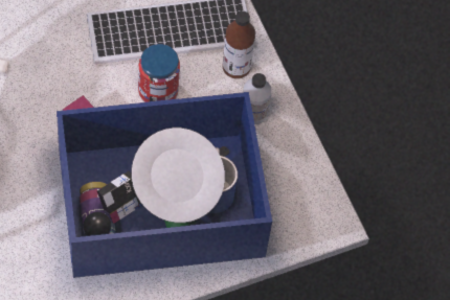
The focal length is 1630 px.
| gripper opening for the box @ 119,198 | 0.2ft |
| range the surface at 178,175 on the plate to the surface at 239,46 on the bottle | 1.1ft |
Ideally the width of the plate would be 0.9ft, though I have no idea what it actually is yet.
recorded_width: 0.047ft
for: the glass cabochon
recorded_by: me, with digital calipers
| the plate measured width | 0.6ft |
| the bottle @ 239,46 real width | 0.2ft |
